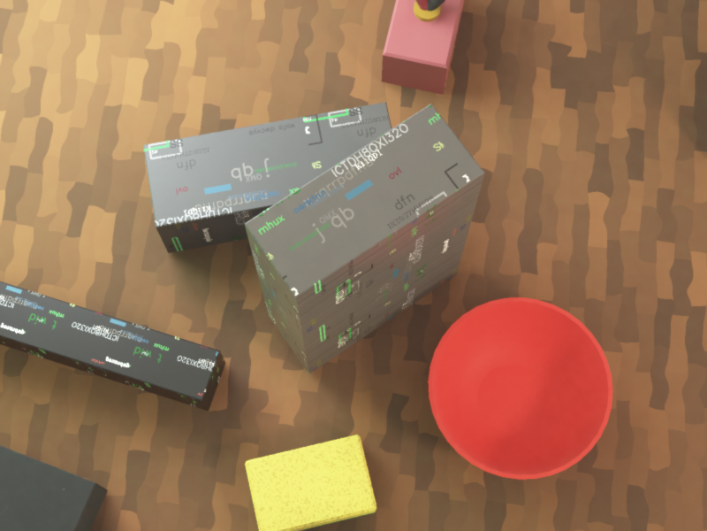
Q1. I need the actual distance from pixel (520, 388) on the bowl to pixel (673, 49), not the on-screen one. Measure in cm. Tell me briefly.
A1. Roughly 32.7 cm in a straight line.

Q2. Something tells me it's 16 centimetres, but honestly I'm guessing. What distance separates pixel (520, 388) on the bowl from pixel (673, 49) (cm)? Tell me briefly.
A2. ~32.7 cm

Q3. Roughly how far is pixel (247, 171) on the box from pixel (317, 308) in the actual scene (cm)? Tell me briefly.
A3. approx 18.2 cm

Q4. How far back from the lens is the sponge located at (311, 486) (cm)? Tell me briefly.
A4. About 91.9 cm from the camera.

